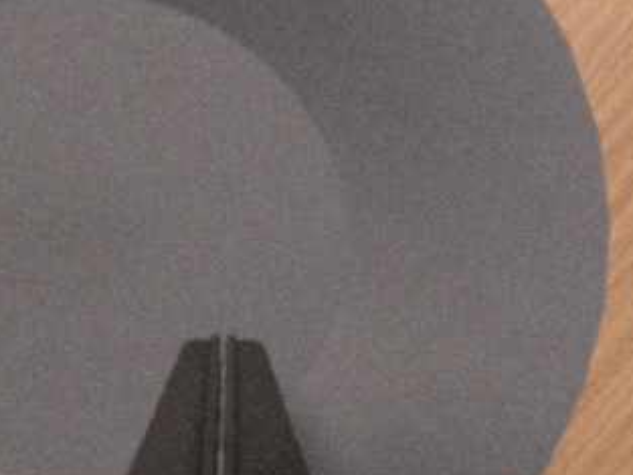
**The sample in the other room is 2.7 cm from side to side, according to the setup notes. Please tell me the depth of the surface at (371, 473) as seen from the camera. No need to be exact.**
15 cm.

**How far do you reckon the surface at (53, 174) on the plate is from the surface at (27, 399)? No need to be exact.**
4 cm.

